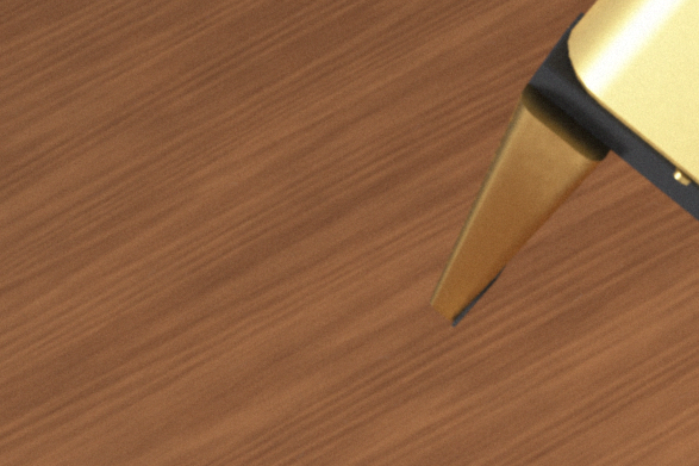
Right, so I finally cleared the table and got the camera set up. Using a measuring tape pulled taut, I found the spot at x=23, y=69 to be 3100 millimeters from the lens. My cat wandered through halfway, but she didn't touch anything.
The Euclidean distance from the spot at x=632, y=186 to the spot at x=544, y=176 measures 1929 millimeters.
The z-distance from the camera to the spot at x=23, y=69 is 3100 millimeters.
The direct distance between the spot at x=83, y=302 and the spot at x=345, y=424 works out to 275 millimeters.
